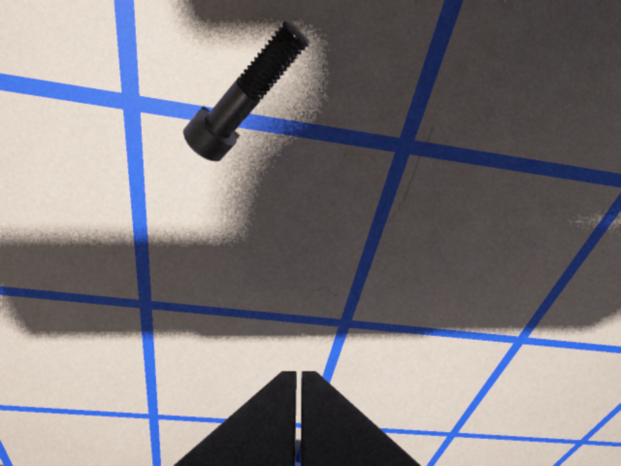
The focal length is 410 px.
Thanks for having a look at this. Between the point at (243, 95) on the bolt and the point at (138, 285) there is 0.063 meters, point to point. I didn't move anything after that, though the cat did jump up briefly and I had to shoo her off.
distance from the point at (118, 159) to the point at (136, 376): 0.078 meters
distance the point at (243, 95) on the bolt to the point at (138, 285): 0.063 meters
